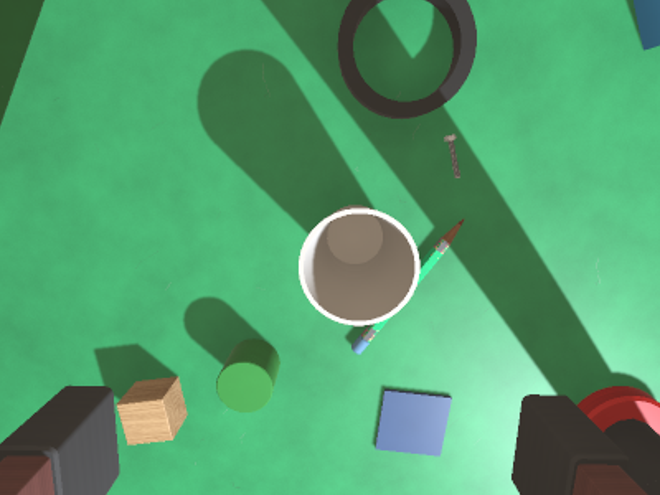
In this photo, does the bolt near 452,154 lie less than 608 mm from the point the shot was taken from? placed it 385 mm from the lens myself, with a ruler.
yes
